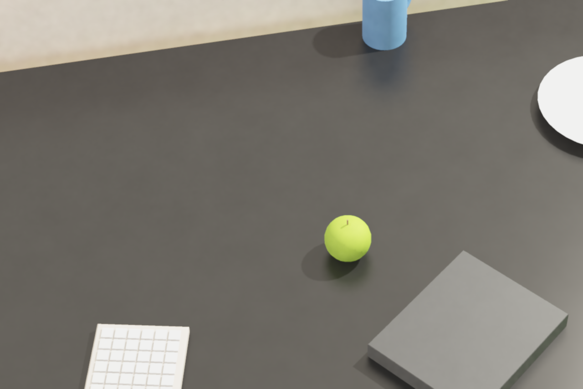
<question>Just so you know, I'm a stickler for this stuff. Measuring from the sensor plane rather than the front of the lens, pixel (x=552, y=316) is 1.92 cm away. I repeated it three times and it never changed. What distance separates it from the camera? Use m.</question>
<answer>That 1.92 cm doesn't fit this picture. I'd estimate 1.92 metres.</answer>
